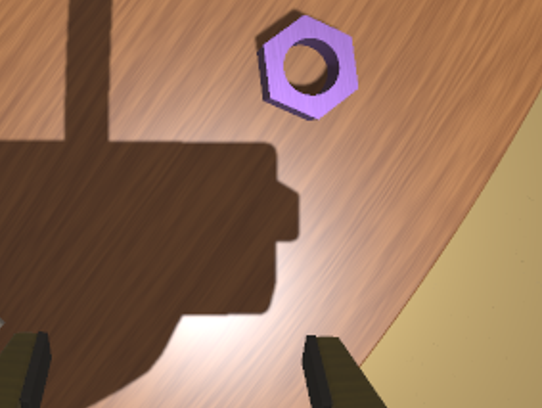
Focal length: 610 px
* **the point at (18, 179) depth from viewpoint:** 25.5cm
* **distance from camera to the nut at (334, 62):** 26cm
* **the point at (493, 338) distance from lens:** 122.8cm
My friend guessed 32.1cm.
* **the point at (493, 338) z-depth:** 122.8cm
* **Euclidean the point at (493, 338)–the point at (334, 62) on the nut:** 112.1cm
